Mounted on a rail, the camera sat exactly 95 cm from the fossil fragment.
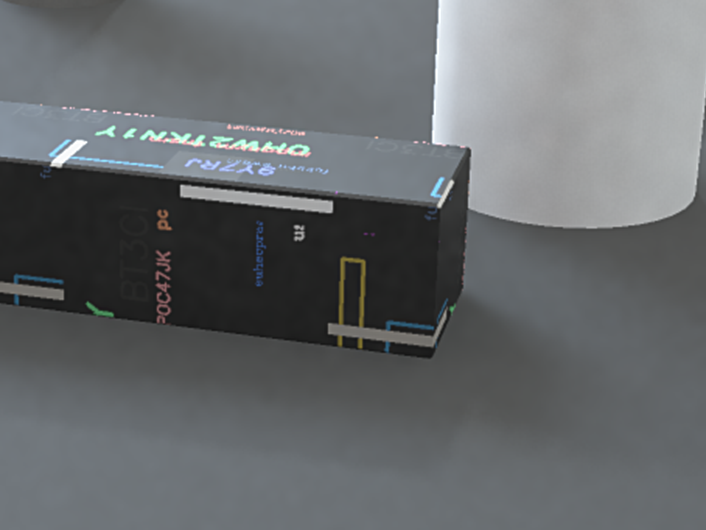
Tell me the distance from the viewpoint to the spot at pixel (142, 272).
Approximately 45.8 cm.

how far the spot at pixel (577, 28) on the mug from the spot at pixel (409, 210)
Roughly 10.7 cm.

